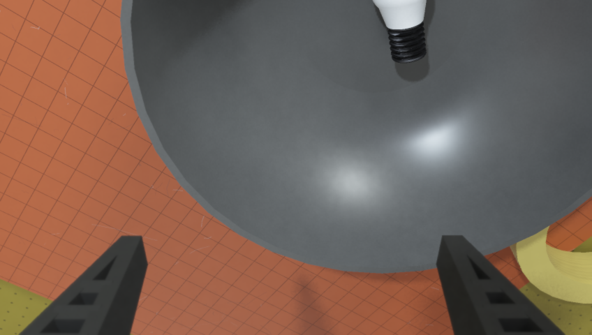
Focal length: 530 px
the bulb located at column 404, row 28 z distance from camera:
0.194 meters
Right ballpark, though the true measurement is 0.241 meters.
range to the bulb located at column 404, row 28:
0.241 meters
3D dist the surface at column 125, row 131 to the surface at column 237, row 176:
0.086 meters
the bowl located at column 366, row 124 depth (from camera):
0.29 meters
